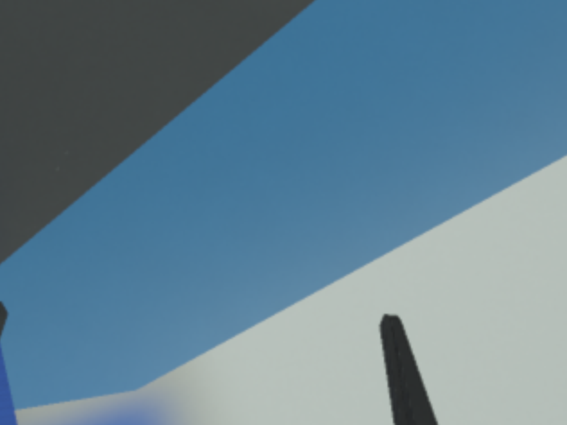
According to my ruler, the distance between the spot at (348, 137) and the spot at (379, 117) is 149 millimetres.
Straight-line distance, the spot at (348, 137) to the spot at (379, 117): 149 millimetres.
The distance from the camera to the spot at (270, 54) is 1789 millimetres.
